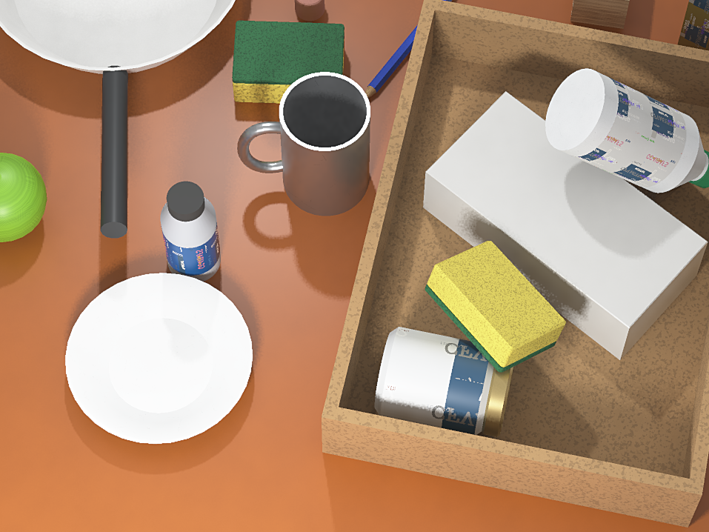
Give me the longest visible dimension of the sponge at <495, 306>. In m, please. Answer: 0.1 m
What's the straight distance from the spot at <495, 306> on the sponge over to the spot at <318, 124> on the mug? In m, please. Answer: 0.25 m
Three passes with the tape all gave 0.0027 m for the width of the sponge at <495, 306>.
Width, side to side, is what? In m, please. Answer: I think there's been a mix-up: it looks like 0.07 m, not 0.0027 m.
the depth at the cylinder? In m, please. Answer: 1.87 m
